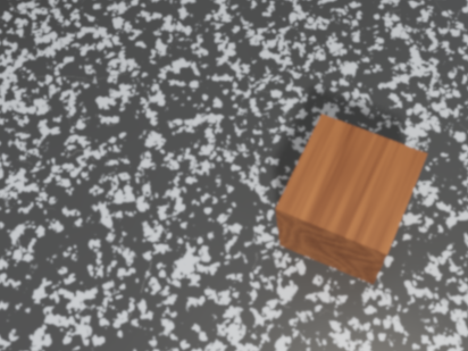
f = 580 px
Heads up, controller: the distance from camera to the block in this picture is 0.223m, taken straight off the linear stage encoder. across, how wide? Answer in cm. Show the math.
Distance ≈ 22.3 cm, as given
Opposite edges: (292, 174), (400, 219)
Span in the image = √((400 - 292)² + (219 - 174)²) = 117 px
Actual span = distance × span in the image / focal length = 22.3 × 117 / 580 = 4.5 cm
